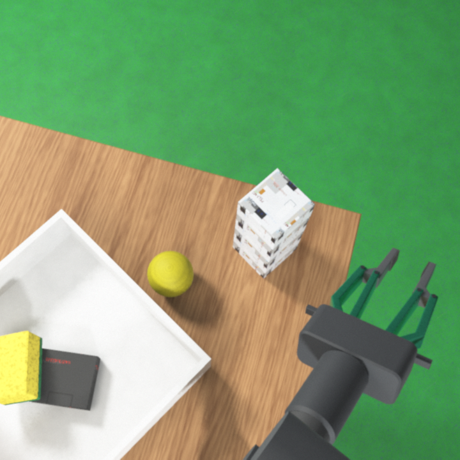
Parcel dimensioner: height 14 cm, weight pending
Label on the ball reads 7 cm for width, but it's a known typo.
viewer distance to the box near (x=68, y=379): 87 cm
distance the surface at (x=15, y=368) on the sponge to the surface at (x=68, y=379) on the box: 7 cm
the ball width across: 6 cm
